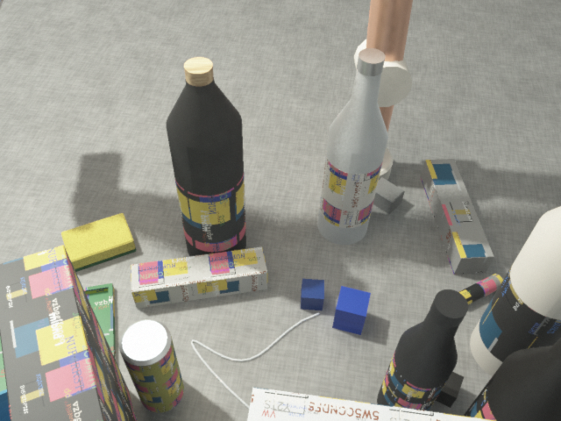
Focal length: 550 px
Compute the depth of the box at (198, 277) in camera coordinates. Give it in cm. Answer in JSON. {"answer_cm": 73.1}
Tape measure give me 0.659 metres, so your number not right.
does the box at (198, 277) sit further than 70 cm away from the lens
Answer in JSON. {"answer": false}
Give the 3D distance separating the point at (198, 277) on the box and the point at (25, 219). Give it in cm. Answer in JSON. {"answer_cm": 27.8}
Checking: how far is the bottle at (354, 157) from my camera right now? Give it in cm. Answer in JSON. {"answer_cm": 62.1}
